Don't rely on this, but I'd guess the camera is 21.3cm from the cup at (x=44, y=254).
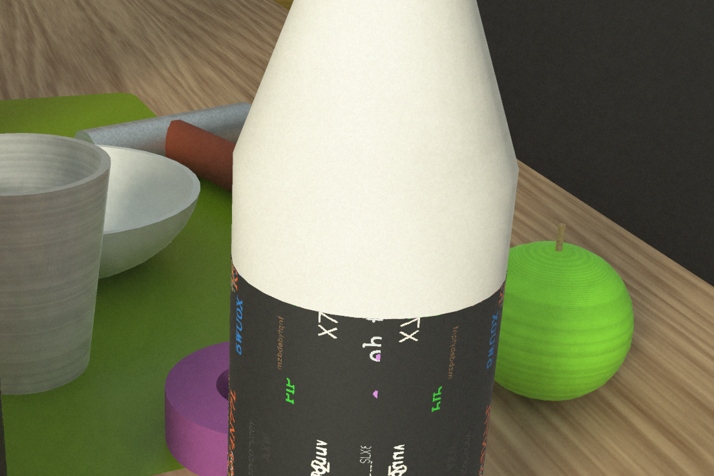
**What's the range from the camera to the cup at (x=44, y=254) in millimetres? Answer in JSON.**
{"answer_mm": 375}

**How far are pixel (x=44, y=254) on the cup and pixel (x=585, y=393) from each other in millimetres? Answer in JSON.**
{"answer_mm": 197}

